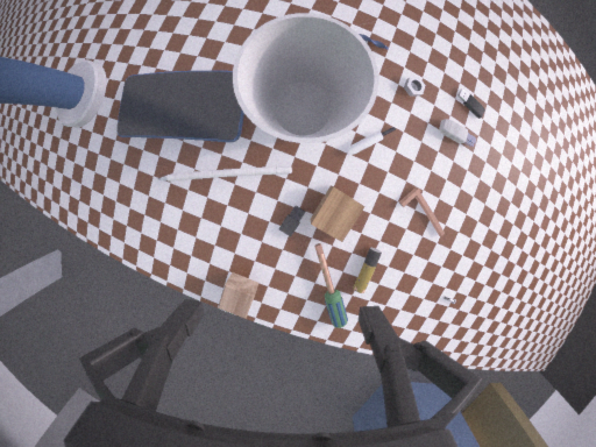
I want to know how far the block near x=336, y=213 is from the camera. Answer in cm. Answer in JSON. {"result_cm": 23.4}
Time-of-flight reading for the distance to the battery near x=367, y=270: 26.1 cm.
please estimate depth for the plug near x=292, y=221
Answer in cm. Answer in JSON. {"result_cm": 25.5}
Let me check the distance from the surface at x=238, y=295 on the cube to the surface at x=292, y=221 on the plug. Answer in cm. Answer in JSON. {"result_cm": 9.4}
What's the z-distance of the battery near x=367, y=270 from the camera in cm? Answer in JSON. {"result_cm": 26.1}
